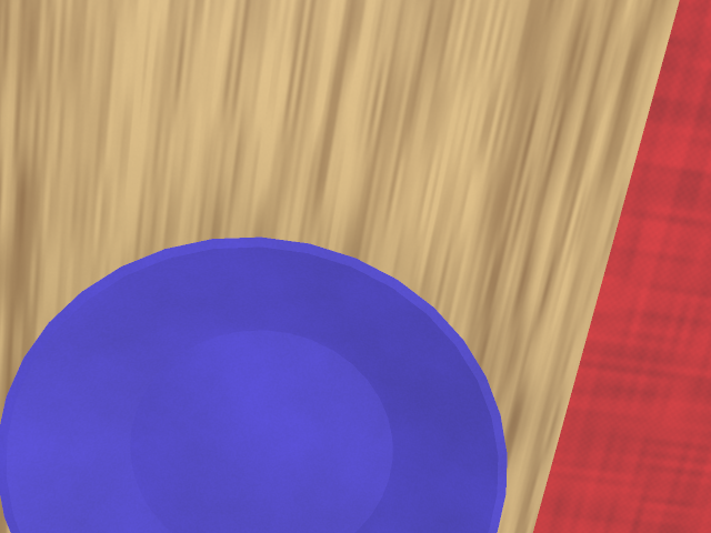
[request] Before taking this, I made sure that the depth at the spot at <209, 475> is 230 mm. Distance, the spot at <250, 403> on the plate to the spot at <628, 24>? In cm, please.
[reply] 17.8 centimeters
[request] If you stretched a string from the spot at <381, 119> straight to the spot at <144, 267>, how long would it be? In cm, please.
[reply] 8.8 centimeters
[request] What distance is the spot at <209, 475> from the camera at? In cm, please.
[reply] 23 centimeters
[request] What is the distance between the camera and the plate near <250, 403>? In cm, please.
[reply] 22.4 centimeters
